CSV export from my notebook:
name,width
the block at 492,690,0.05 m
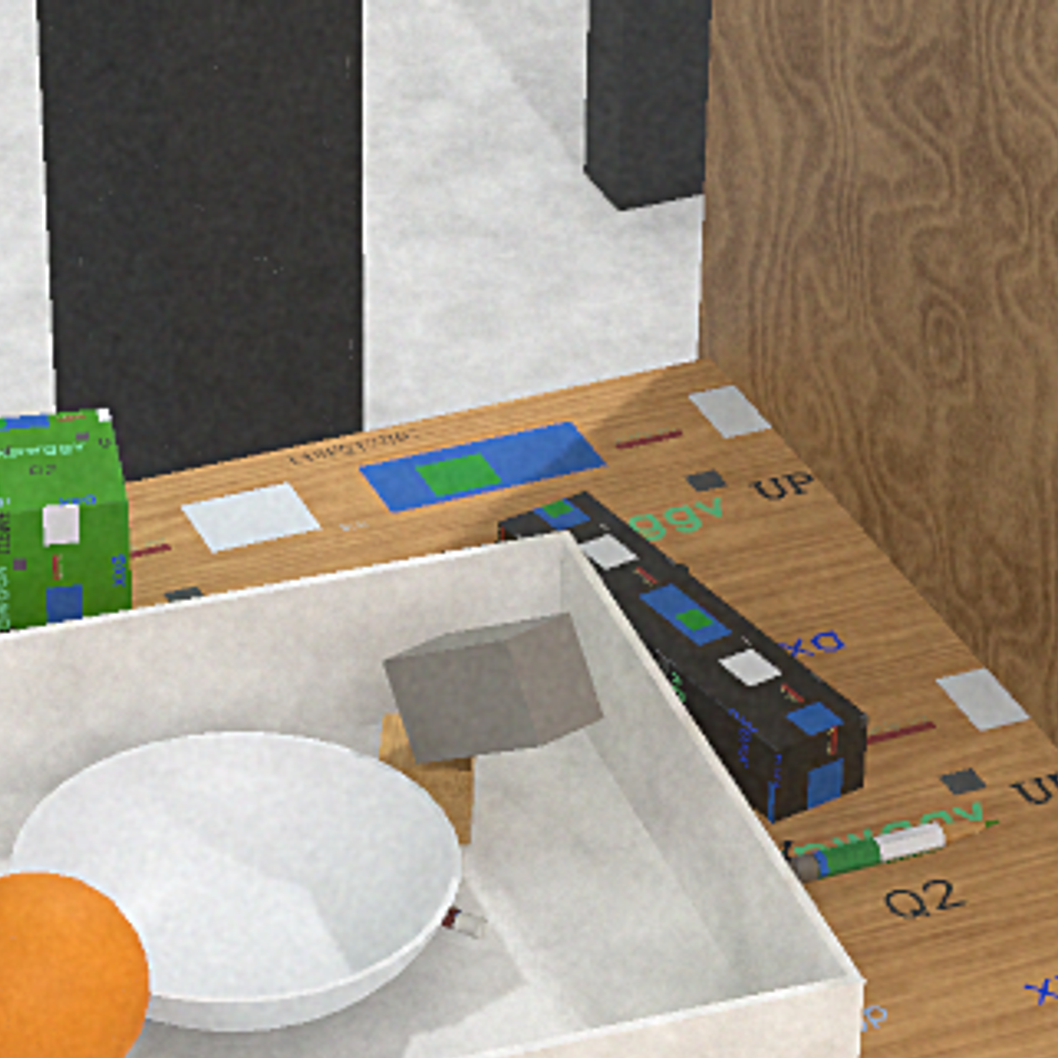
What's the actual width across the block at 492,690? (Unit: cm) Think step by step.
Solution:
Actual size = 5.0 cm, as given
There's nothing to calculate: the width is 5.0 cm.
